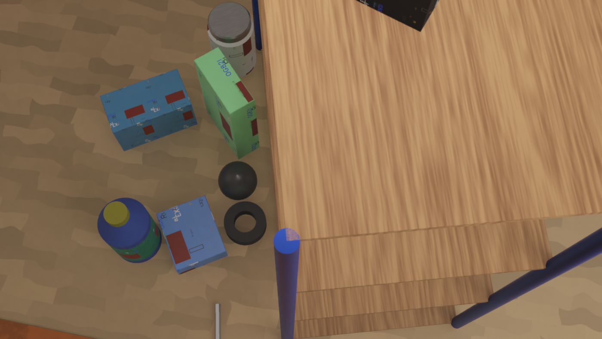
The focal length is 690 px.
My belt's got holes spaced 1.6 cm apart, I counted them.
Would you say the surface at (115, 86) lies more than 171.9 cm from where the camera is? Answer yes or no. No
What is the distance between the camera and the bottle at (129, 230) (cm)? Approximately 88.1 cm
